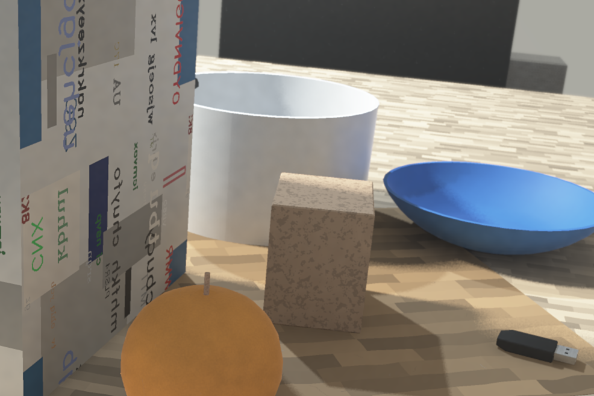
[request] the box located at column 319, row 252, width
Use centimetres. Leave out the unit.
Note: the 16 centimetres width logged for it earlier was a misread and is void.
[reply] 5.7
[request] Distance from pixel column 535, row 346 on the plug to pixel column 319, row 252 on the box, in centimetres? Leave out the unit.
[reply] 13.3
